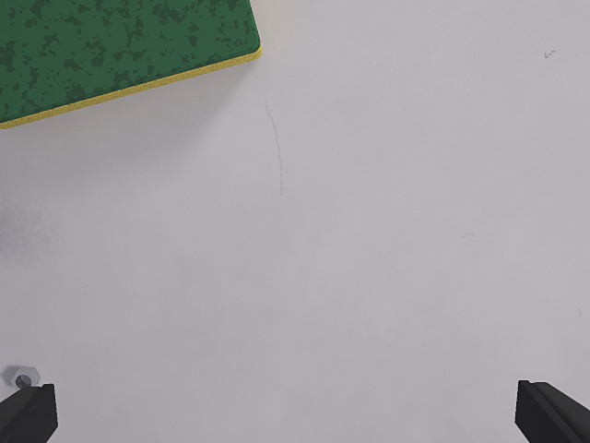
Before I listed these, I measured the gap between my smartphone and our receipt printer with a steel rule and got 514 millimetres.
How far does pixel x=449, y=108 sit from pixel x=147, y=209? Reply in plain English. Pixel x=147, y=209 and pixel x=449, y=108 are 131 millimetres apart.
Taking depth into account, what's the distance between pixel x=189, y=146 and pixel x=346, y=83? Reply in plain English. Straight-line distance, pixel x=189, y=146 to pixel x=346, y=83: 69 millimetres.
